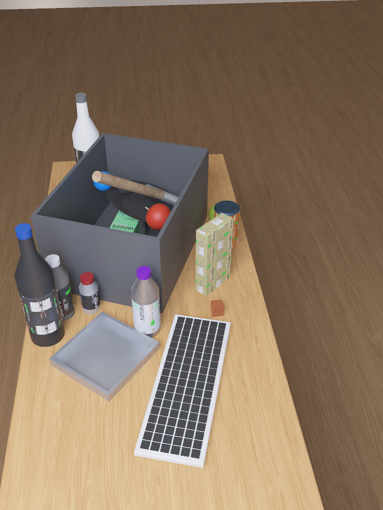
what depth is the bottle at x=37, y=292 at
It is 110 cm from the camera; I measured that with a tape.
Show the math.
Distance from the camera ≈ 110.0 cm (from the question)
So the depth is 110.0 cm.
